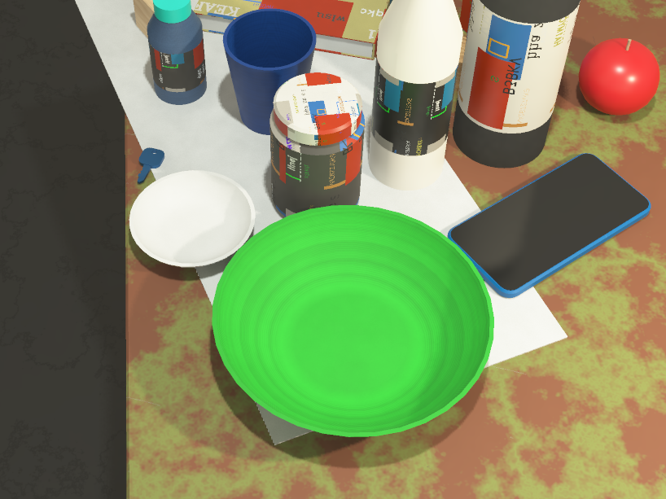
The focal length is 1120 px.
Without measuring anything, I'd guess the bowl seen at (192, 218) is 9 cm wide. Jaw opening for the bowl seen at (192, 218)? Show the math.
Depth: about 84.4 cm
Edges: (129, 218), (254, 218)
Apparent span = 254 - 129 = 125 px
Physical span = depth * apparent span / focal length = 84.4 * 125 / 1120 = 9.4 cm
